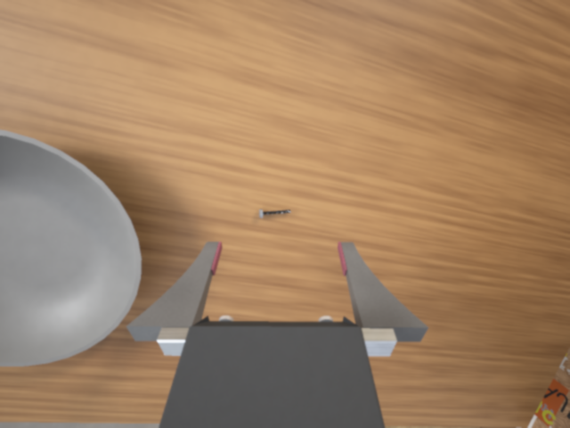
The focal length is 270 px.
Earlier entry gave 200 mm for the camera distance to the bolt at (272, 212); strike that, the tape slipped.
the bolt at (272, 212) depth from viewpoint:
212 mm
